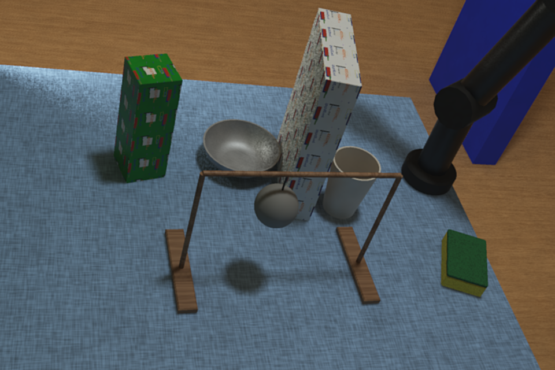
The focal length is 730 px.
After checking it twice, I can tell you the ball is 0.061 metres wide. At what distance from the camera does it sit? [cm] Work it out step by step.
Actual size = 6.1 cm (given)
Opposite edges: (254, 206), (298, 206)
Apparent size = 298 − 254 = 44 px
Distance = focal length × actual size ÷ apparent size = 730 × 6.1 ÷ 44 = 101.2 cm
